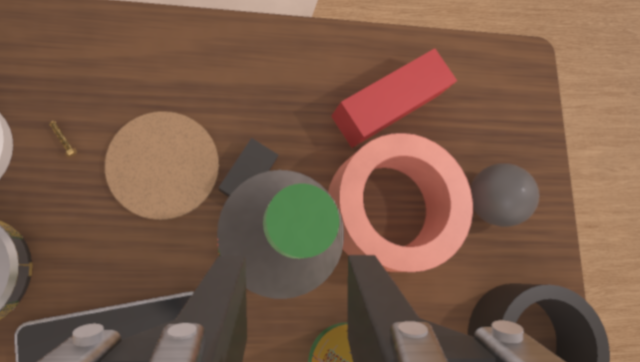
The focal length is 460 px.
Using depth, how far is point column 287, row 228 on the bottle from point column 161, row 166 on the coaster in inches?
approximately 9.5 in

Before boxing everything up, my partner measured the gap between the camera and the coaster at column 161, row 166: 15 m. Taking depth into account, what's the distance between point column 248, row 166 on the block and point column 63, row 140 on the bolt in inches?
approximately 6.2 in

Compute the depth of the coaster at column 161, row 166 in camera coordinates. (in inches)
That 15 m doesn't fit this picture. I'd estimate 15.4 in.

